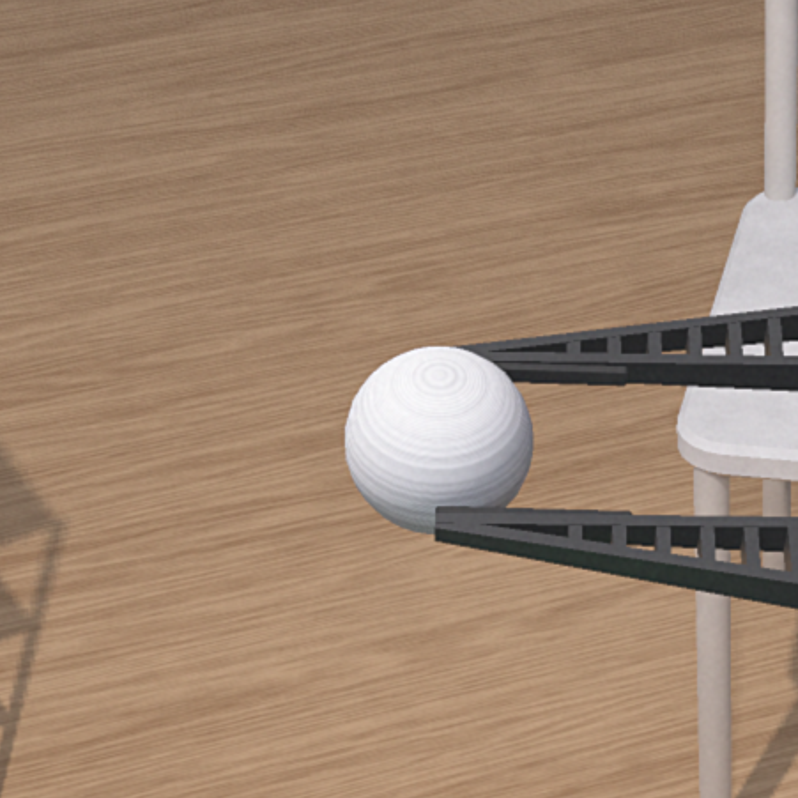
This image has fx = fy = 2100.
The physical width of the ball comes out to 38 millimeters.
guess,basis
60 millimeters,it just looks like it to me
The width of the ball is 38 millimeters.
